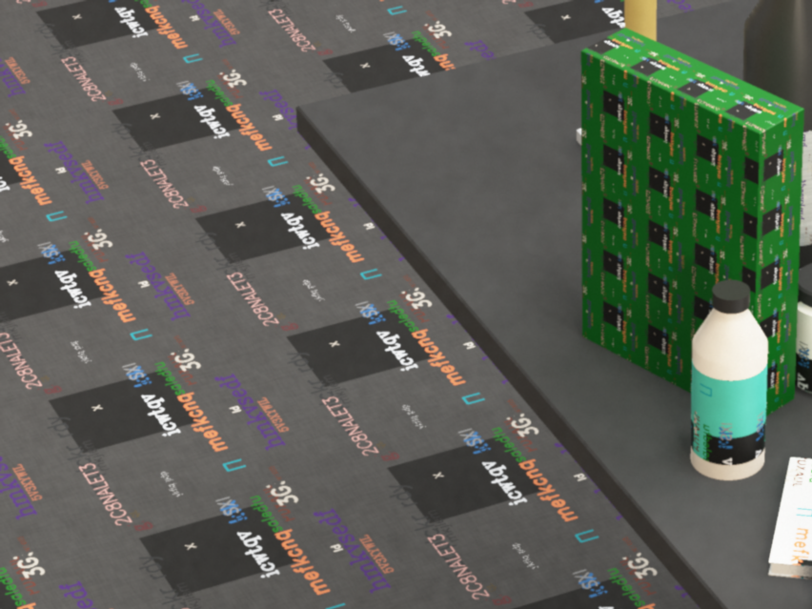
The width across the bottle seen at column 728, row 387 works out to 0.06 m.
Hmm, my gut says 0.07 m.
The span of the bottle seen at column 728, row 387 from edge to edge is 0.06 m.
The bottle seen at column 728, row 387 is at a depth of 3.01 m.
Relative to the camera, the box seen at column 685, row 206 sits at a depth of 3.07 m.
